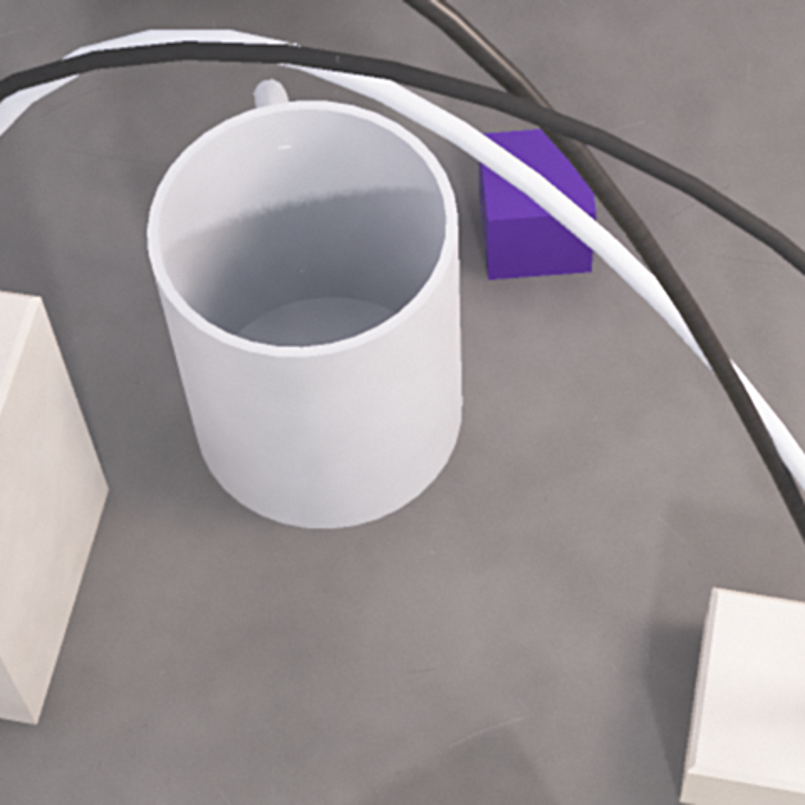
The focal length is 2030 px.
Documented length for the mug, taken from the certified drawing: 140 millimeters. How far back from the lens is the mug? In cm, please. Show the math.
Physical span = 14.0 cm (as stated)
Endpoints: (299, 102), (310, 527)
Apparent span = sqrt((310 - 299)^2 + (527 - 102)^2) = 425 px
Distance from the camera = focal length * physical span / apparent span = 2030 * 14.0 / 425 = 66.9 cm
